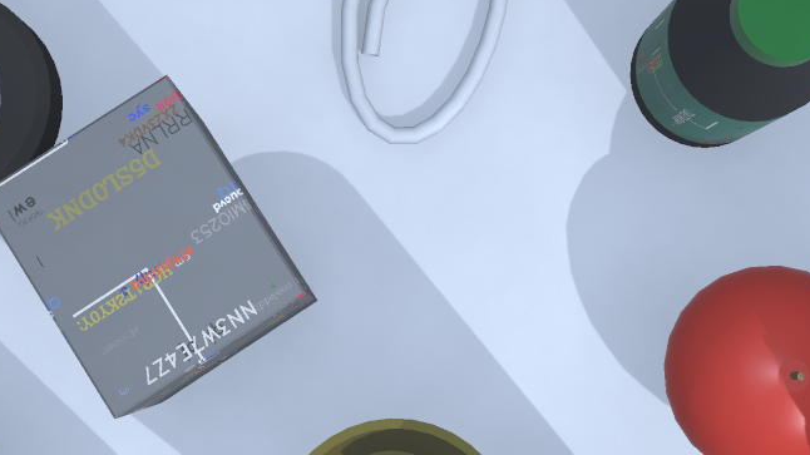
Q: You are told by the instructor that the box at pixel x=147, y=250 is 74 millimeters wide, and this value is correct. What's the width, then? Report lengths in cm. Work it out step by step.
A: Real size = 7.4 cm (given)
There's nothing to calculate: the width is 7.4 cm.
